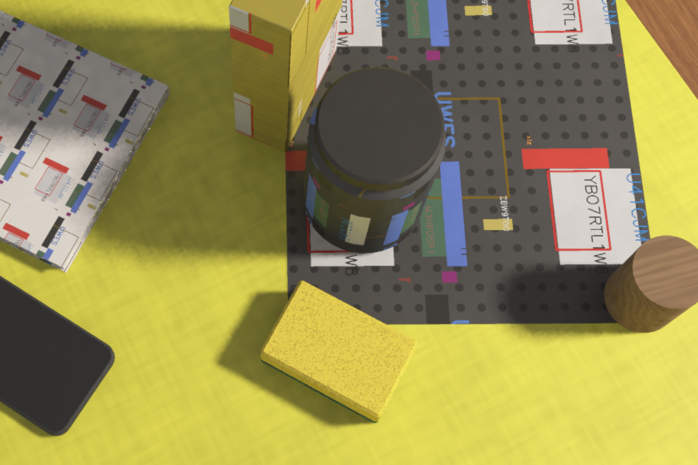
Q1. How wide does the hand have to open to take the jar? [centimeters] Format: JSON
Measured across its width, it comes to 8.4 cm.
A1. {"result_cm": 8.4}

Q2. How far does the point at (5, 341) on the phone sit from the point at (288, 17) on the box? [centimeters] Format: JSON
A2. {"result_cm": 30.5}

